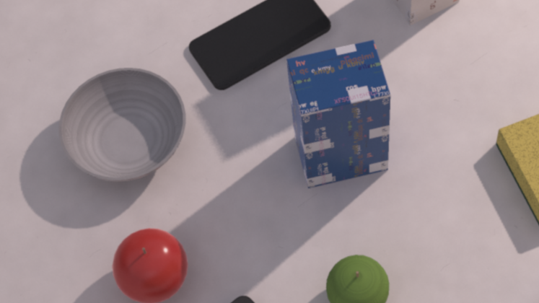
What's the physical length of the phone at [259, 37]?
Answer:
~15 centimetres.
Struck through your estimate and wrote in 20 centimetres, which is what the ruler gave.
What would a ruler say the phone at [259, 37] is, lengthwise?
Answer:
20 centimetres.
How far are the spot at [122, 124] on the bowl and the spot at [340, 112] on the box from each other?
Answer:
~38 centimetres.
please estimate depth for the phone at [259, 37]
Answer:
~189 centimetres.
